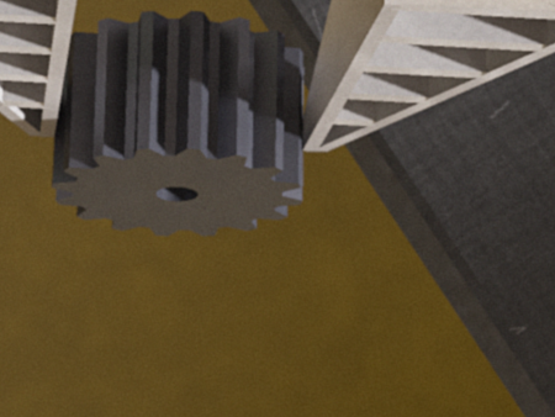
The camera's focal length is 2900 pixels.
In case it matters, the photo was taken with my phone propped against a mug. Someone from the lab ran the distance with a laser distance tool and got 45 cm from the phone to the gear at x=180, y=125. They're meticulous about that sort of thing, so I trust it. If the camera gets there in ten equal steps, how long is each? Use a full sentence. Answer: That would be 4.5 cm.
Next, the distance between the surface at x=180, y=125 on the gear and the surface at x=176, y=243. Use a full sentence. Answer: The 3D distance between the surface at x=180, y=125 on the gear and the surface at x=176, y=243 comes to 126.3 cm.
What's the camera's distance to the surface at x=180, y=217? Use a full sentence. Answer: The surface at x=180, y=217 sits 47.6 cm from the camera.
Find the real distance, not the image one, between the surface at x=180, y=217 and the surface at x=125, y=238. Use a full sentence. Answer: Taking depth into account, the surface at x=180, y=217 and the surface at x=125, y=238 are 123.7 cm apart.
